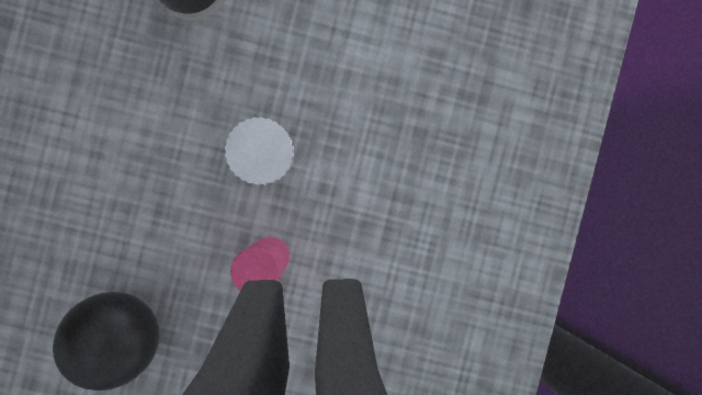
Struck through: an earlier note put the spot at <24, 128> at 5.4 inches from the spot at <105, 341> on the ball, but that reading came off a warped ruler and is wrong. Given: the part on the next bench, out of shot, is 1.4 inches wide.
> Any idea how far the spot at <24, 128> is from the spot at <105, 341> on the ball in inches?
7.2 inches.
